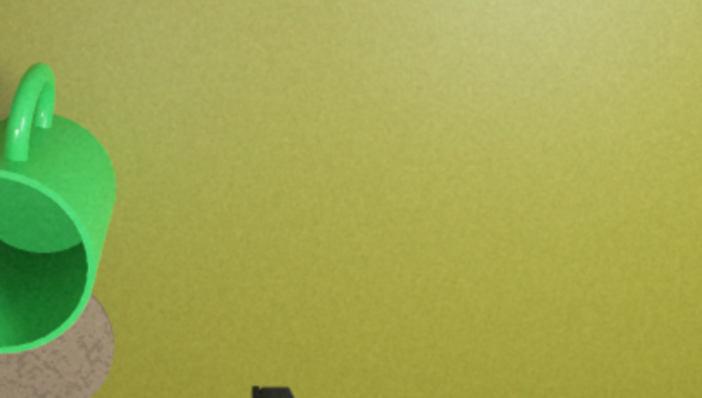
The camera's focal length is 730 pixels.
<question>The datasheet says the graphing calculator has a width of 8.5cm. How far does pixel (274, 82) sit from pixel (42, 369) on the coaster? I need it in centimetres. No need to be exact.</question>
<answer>22</answer>
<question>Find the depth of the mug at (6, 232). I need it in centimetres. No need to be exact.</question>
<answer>39</answer>
